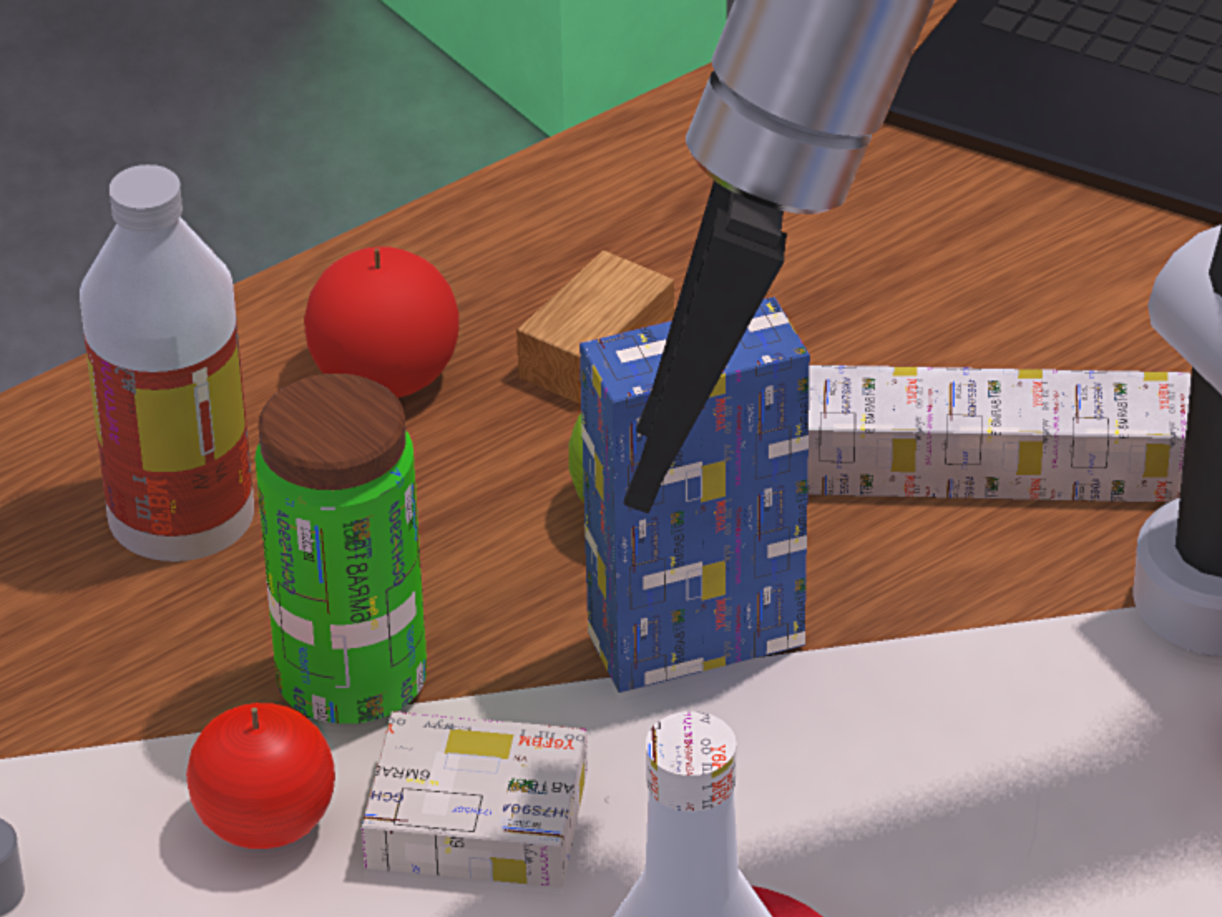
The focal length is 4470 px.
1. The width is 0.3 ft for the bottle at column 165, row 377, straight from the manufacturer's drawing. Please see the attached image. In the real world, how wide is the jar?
The jar measures 0.3 ft across.
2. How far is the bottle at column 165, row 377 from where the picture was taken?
Along the camera's viewing axis, the bottle at column 165, row 377 is 8.7 ft out.
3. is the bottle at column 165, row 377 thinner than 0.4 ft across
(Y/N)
Y
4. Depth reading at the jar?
Seen from the camera, the jar lies at a depth of 8.4 ft.
